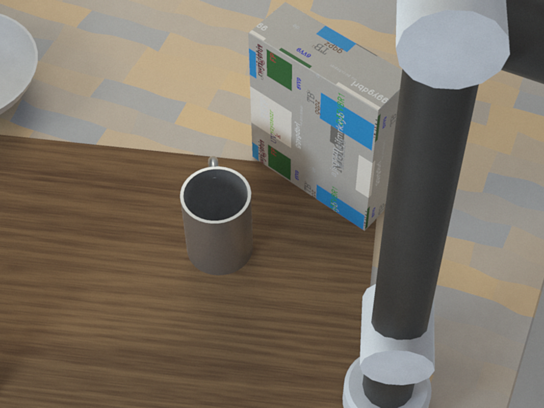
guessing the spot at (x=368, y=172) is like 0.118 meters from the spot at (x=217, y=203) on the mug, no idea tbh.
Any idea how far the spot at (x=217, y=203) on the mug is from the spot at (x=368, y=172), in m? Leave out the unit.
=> 0.164
